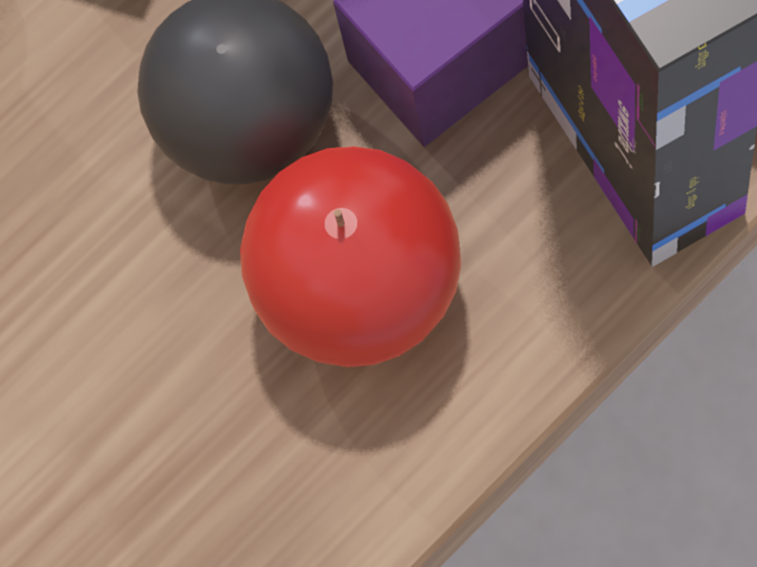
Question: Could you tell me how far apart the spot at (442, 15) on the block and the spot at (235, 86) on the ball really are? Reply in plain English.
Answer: Somewhere around 2.9 inches.

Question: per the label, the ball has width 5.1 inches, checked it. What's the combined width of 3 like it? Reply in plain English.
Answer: Going by the figure you gave, it's 15.3 inches.

